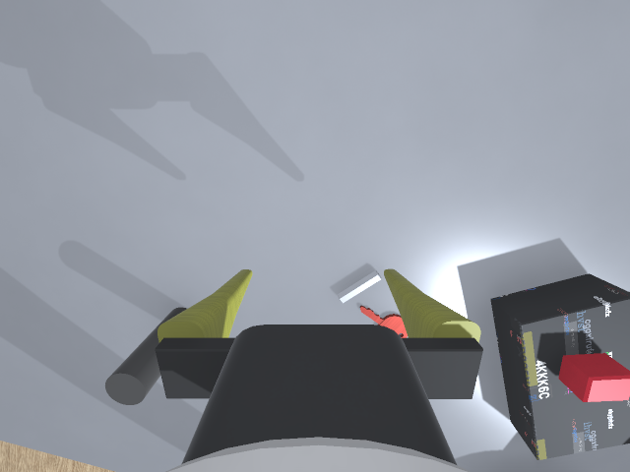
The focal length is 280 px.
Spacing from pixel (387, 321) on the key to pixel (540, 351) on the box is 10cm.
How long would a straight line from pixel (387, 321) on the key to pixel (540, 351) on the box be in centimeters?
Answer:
I get 10cm.
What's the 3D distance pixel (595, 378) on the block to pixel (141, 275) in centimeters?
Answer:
Straight line: 31cm.
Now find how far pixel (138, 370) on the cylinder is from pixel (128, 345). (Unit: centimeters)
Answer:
I get 9cm.
